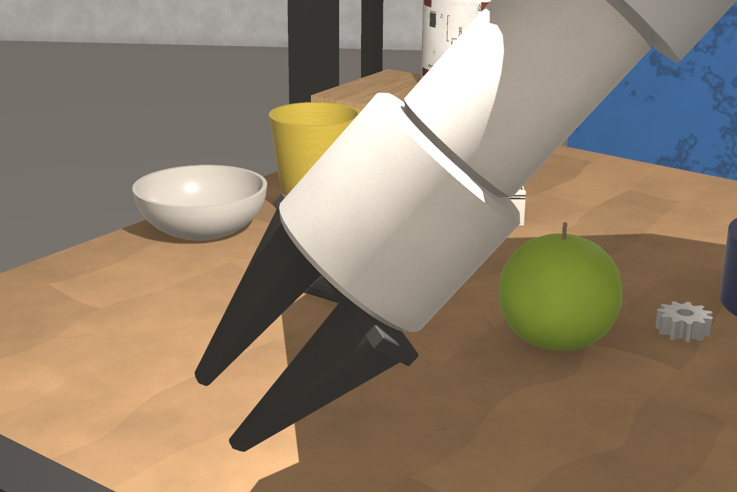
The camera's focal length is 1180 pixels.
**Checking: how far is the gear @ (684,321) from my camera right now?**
718 millimeters

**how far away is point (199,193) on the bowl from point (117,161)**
2239 millimeters

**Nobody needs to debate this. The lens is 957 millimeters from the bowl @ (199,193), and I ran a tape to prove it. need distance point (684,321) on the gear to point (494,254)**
177 millimeters

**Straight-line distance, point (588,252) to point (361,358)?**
314 millimeters

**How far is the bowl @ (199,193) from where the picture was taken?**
957 millimeters

